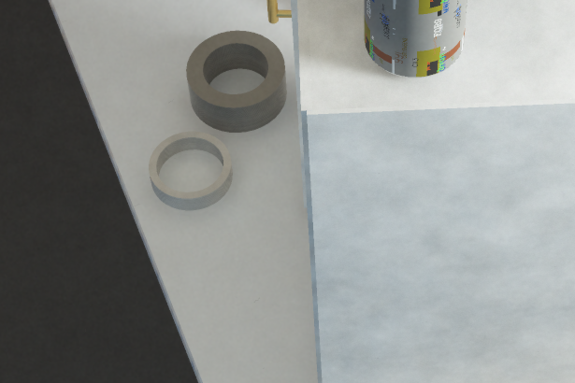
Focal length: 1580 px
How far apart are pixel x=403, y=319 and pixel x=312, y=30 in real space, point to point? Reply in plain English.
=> 32 centimetres
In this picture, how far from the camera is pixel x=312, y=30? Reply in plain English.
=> 119 centimetres, roughly.
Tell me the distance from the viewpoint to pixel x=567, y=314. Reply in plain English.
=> Roughly 139 centimetres from the viewpoint.
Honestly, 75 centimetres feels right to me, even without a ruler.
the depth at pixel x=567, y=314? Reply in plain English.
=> Roughly 139 centimetres.
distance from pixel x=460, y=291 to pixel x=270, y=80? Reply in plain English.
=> Roughly 54 centimetres.
